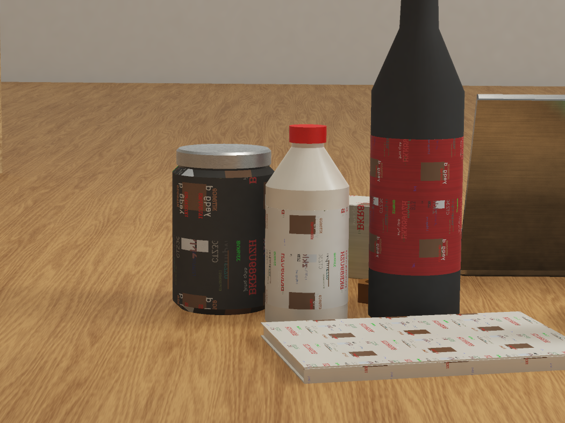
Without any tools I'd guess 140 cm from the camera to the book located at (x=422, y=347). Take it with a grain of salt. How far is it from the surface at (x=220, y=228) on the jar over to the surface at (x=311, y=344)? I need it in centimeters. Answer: 17.6
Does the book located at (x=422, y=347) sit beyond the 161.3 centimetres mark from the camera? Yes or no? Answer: No.
